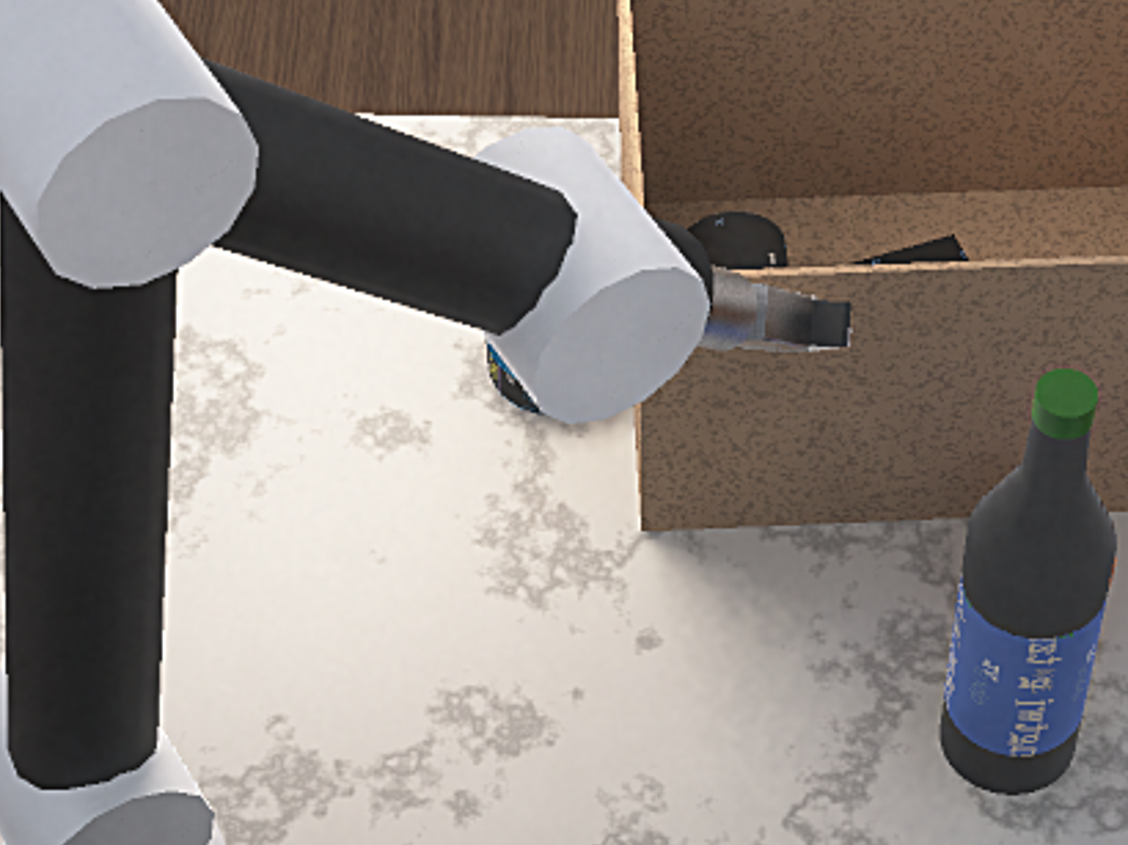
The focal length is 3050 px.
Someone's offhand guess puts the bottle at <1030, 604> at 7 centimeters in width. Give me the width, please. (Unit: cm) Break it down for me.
Distance ≈ 153.6 cm
Edge pixels: (965, 567), (1105, 595)
Size in pixels = sqrt((1105 - 965)^2 + (595 - 567)^2) = 143 px
True size = distance * size in pixels / focal length = 153.6 * 143 / 3050 = 7.2 cm
